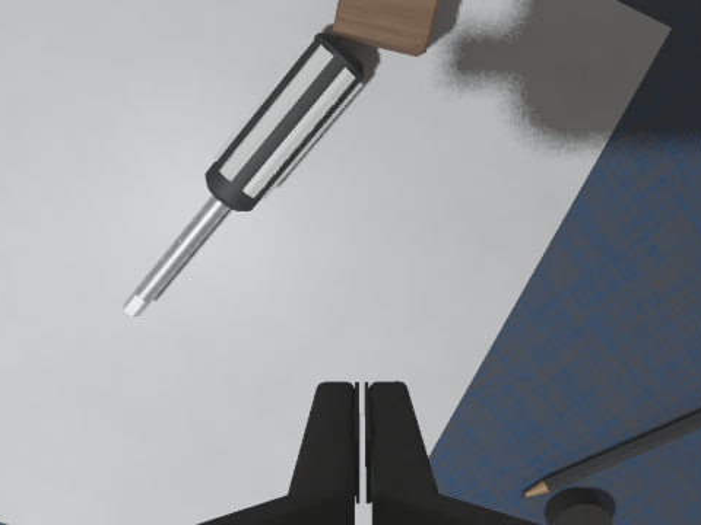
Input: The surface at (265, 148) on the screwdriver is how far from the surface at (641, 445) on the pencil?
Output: 22.5 centimetres
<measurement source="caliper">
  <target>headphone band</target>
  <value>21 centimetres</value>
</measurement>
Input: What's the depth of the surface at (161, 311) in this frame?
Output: 23.8 centimetres
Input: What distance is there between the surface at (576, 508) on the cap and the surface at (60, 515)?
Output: 26.7 centimetres
